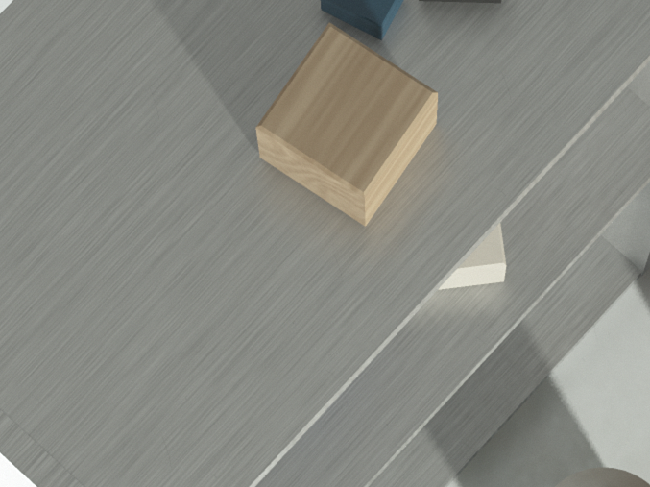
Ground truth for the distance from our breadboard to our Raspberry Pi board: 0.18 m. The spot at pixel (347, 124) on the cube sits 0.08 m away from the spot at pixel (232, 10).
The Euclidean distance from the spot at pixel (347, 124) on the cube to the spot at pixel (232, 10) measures 0.08 m.
